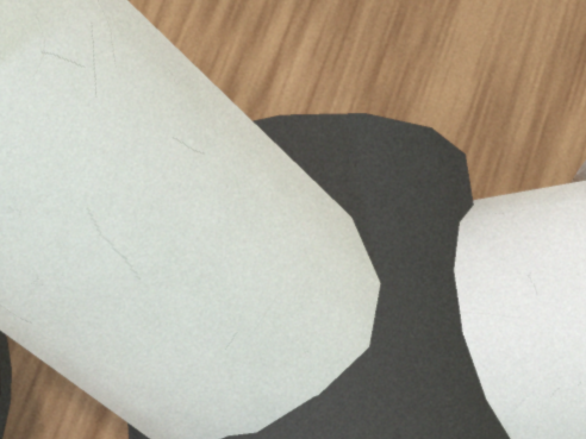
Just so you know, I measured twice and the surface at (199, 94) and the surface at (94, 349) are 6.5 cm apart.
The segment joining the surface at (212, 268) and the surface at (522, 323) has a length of 10.5 cm.
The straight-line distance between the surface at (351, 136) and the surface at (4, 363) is 21.6 cm.
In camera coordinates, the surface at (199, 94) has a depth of 47.2 cm.
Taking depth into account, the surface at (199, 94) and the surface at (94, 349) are 6.5 cm apart.
